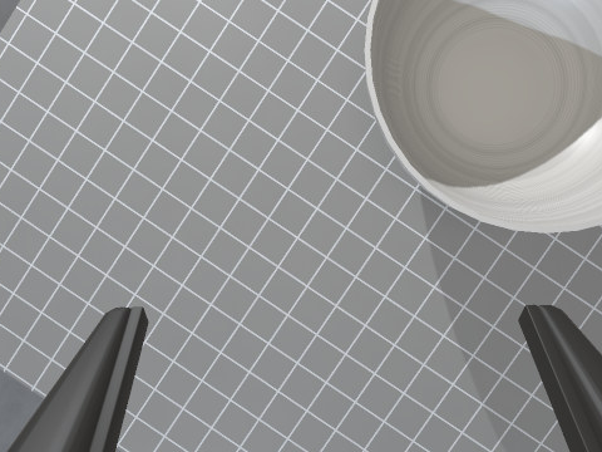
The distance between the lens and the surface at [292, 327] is 0.35 m.
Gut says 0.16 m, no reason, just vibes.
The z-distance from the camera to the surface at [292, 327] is 0.35 m.
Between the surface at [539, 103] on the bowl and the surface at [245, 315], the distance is 0.25 m.
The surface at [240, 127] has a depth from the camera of 0.35 m.
